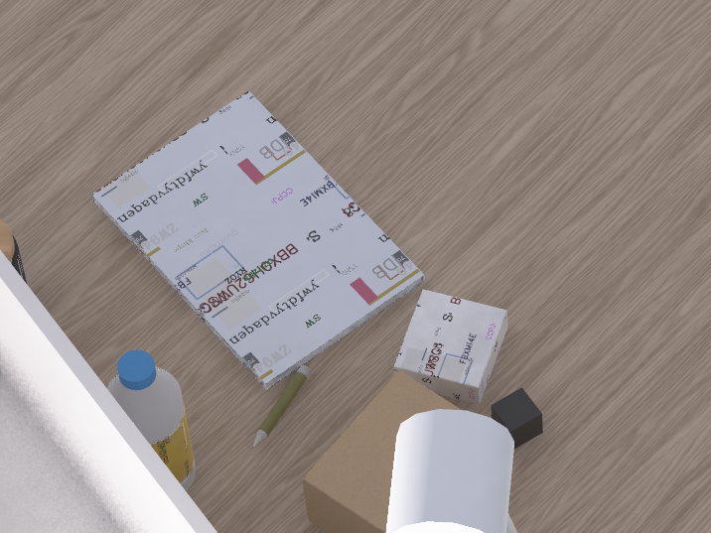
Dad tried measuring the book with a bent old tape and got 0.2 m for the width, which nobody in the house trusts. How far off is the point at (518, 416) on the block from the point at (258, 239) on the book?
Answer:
0.3 m
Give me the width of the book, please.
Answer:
0.17 m
